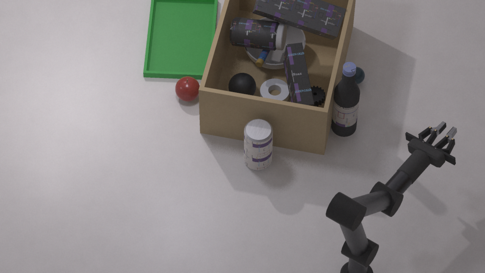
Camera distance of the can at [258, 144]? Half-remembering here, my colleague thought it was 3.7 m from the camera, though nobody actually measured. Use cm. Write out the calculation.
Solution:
Real size ≈ 6.4 cm
Edge pixels: (244, 144), (272, 144)
Size in pixels = 272 - 244 = 28 px
Focal length ≈ 1540 px
Distance = focal length · real size / size in pixels = 1540 · 6.4 / 28 = 352.0 cm
